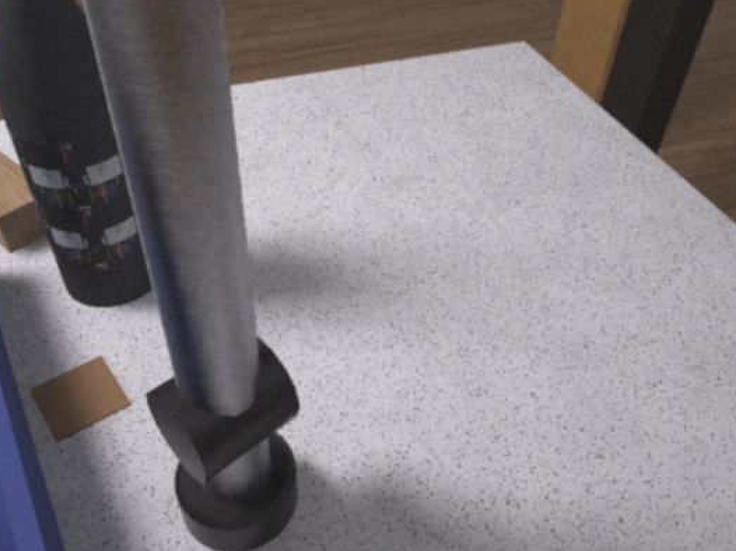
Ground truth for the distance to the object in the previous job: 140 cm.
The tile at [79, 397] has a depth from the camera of 48.1 cm.
